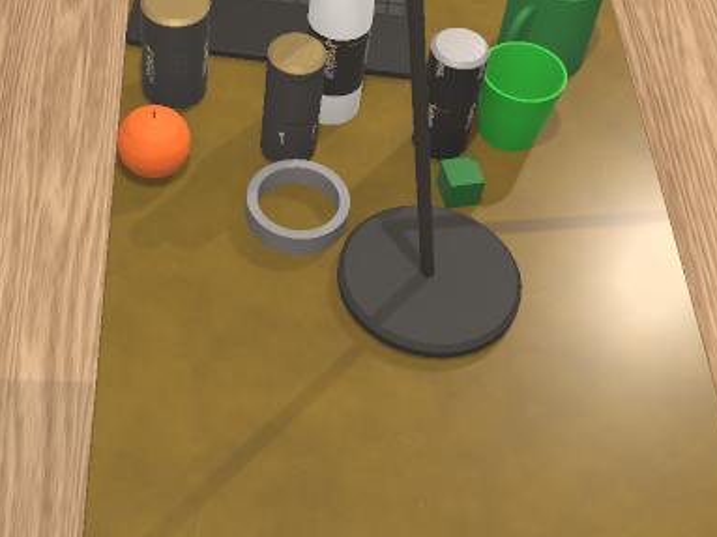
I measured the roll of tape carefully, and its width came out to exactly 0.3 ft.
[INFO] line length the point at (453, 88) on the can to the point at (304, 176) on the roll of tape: 0.5 ft
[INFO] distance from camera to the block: 4.1 ft
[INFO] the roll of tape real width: 0.3 ft
